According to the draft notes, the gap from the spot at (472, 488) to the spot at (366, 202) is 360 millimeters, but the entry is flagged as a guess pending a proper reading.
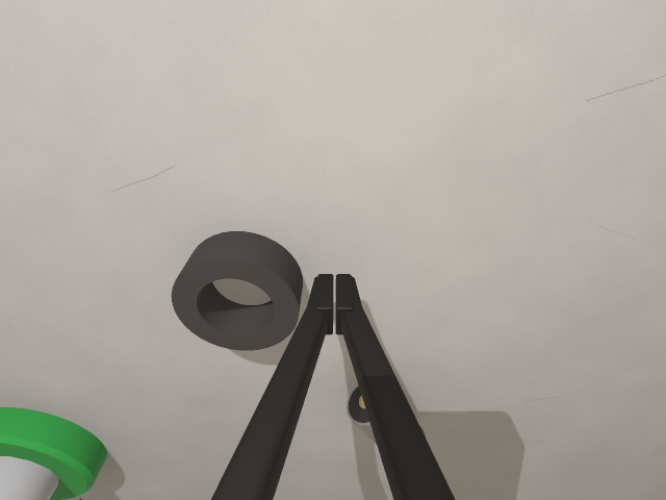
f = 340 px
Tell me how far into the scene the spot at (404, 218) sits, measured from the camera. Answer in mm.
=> Roughly 138 mm
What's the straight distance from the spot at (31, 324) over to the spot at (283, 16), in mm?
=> Roughly 192 mm
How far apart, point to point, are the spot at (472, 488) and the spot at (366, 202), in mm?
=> Roughly 268 mm
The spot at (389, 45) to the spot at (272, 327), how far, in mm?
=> Roughly 113 mm
